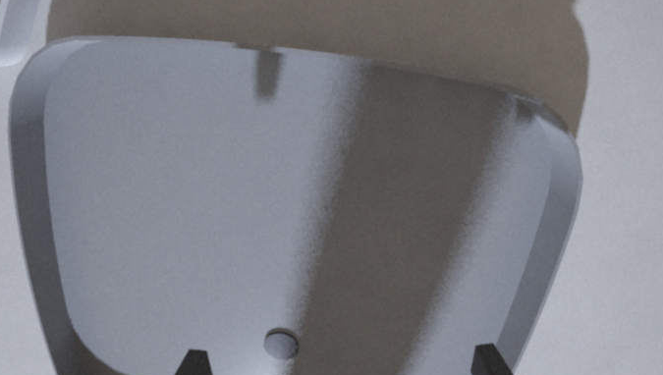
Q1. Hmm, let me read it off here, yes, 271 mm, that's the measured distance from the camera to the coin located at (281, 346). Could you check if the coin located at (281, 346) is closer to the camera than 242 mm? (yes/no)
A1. no

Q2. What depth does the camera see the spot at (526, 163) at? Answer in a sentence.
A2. The z-distance from the camera to the spot at (526, 163) is 225 mm.

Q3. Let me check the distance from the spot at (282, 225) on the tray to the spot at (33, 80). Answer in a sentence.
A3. Measured point to point, the spot at (282, 225) on the tray and the spot at (33, 80) are 181 mm apart.

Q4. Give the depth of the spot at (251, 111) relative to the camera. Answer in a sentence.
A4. The distance from the camera to the spot at (251, 111) is 225 mm.

